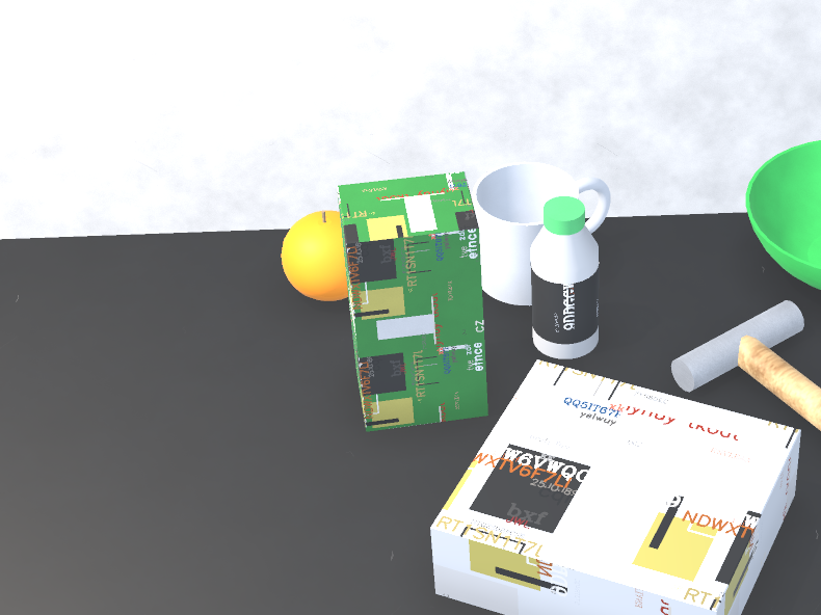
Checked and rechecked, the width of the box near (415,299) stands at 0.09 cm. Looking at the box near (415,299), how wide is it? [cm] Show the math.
0.09 cm can't be right, so I'll go by the picture.
Depth ≈ 136.4 cm
Edge pixels: (350, 308), (482, 294)
Apparent size = √((482 − 350)² + (308 − 294)²) = 133 px
Focal length ≈ 1990 px
True size = depth × apparent size / focal length = 136.4 × 133 / 1990 = 9.1 cm
